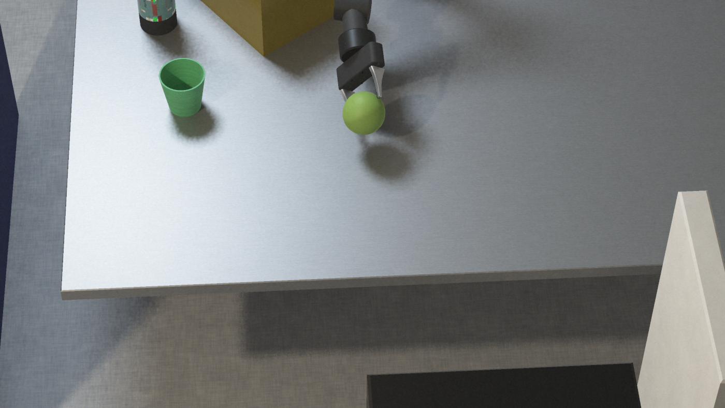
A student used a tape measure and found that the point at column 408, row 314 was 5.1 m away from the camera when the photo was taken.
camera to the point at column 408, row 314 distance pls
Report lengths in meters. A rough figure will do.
Using the given value, 5.1 m.

